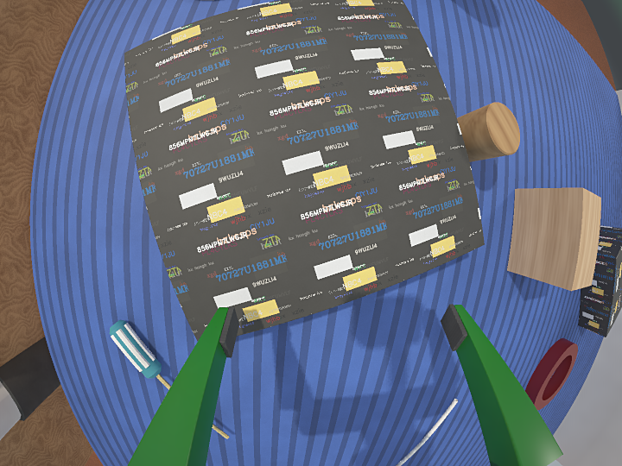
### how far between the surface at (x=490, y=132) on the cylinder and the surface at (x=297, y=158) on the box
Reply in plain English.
The distance from the surface at (x=490, y=132) on the cylinder to the surface at (x=297, y=158) on the box is 4.5 inches.

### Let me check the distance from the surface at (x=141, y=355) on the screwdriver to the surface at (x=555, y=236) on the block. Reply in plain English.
Measured in 3D, the distance from the surface at (x=141, y=355) on the screwdriver to the surface at (x=555, y=236) on the block is 12.3 inches.

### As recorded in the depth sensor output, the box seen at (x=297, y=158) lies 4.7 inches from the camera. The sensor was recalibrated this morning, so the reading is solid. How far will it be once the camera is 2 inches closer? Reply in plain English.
It works out to 2.7 inches.

